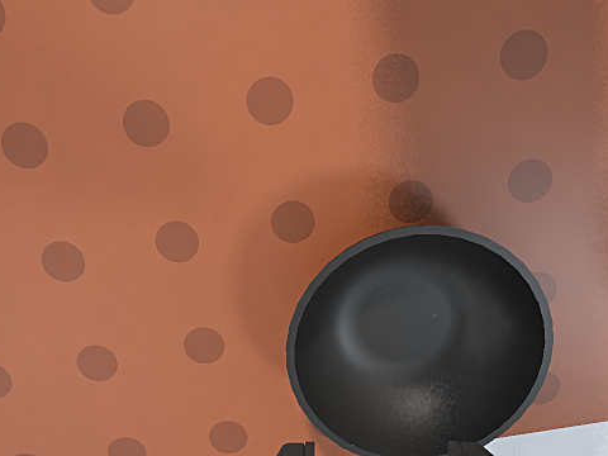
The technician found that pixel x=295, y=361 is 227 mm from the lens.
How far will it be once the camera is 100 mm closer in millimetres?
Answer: 127 mm
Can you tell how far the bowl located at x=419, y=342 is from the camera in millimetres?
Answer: About 261 mm
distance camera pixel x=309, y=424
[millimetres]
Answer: About 281 mm
